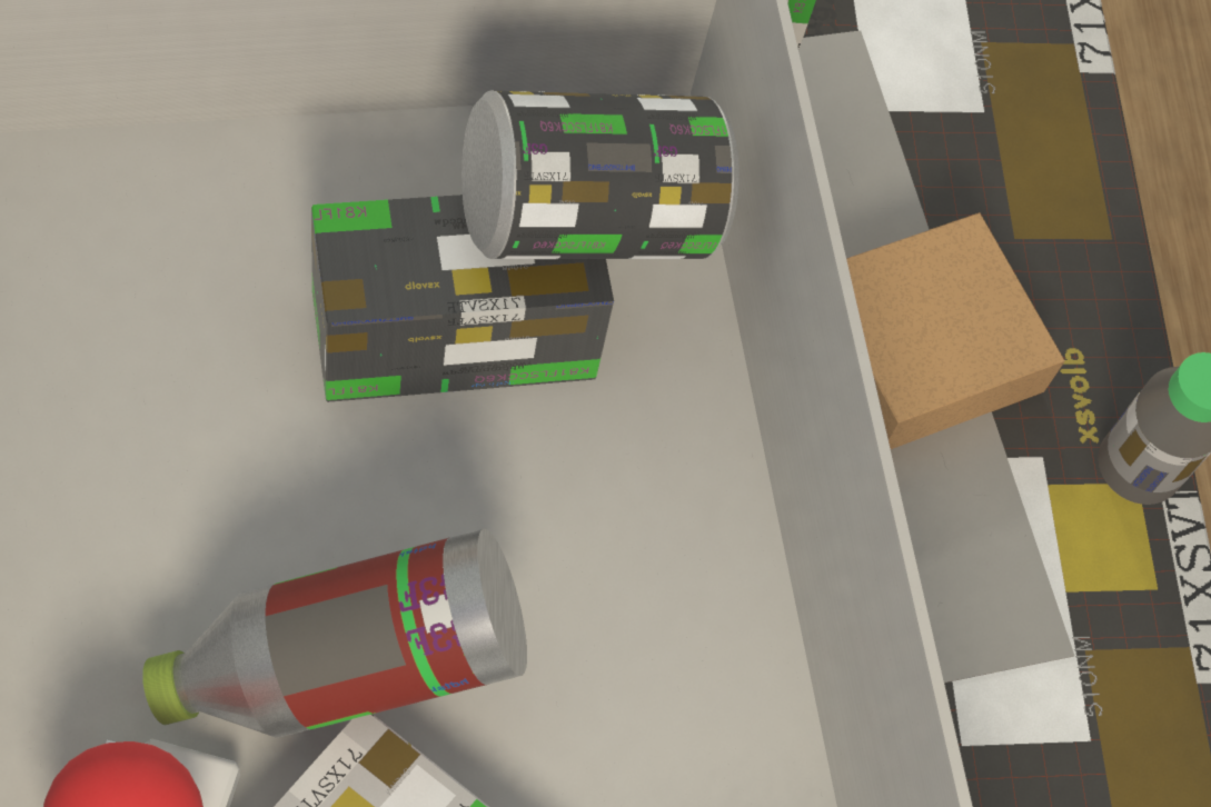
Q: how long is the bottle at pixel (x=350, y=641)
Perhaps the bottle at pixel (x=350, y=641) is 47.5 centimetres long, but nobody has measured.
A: 16.3 centimetres
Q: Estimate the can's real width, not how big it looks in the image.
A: 7.2 centimetres
